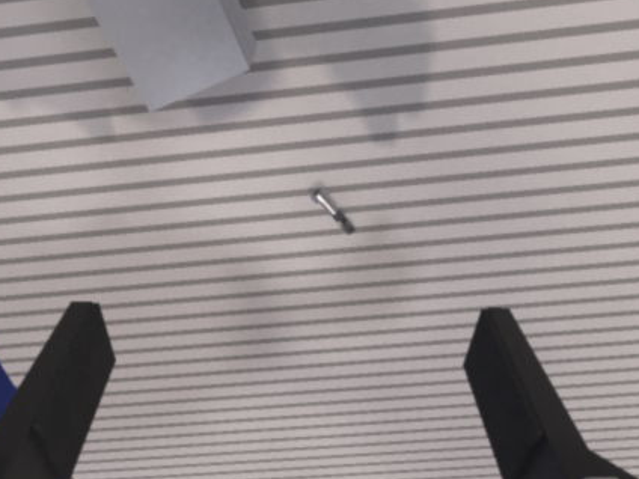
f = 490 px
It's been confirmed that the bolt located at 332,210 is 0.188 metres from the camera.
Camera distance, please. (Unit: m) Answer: 0.188 metres, as you mentioned.
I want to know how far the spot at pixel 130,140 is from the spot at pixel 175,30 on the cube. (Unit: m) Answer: Straight line: 0.059 metres.
